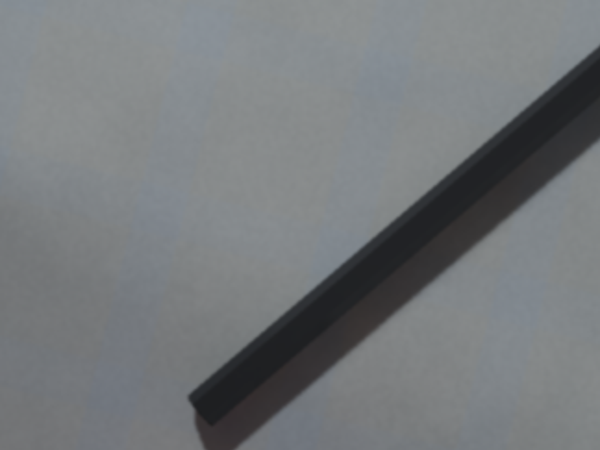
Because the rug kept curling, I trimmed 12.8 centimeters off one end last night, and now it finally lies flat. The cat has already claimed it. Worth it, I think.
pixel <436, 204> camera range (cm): 34.9
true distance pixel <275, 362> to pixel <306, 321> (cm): 0.6
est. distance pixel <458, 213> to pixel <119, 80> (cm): 4.4
